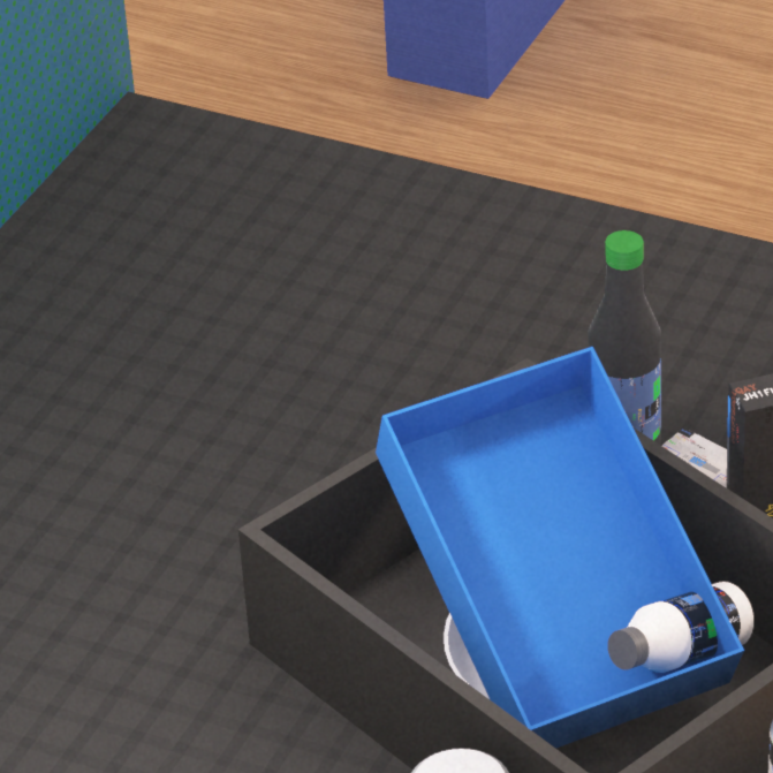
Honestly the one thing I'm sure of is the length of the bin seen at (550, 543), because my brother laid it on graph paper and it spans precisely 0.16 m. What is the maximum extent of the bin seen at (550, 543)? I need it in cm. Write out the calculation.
Physical size = 16.0 cm, as given
So the length is 16.0 cm.
